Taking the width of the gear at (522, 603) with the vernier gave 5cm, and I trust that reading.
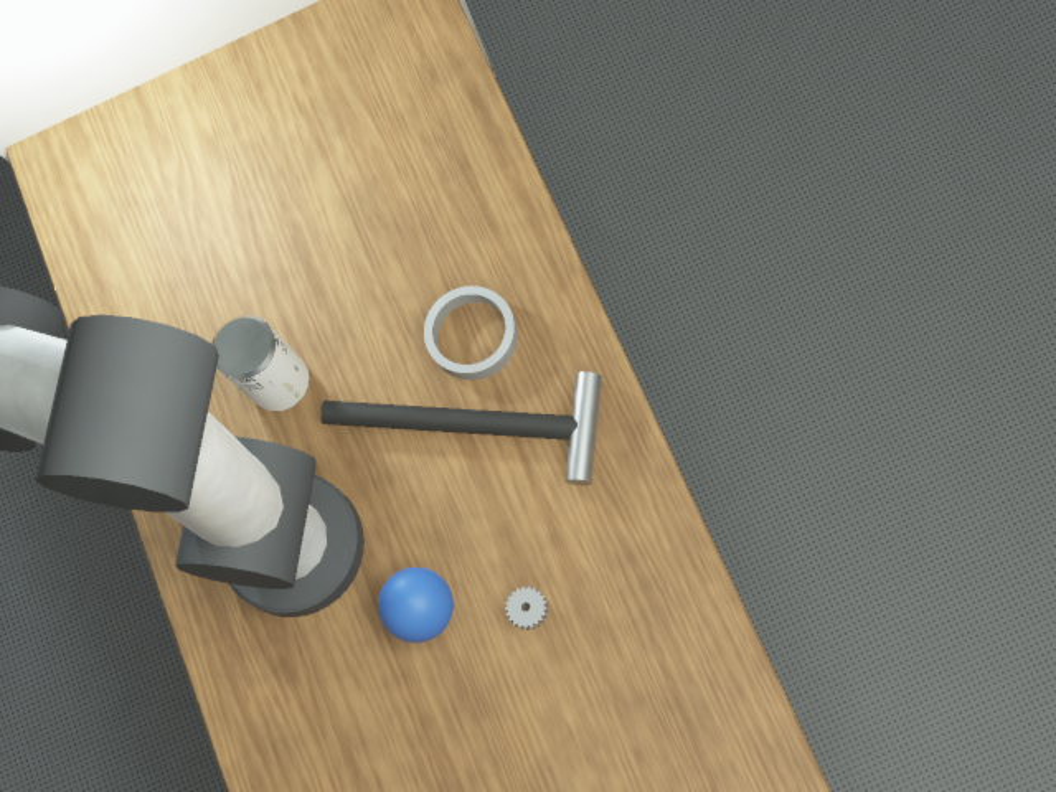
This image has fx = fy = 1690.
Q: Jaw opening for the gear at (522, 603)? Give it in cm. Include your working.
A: True size = 5.0 cm (from the question)
Answer: 5.0 cm
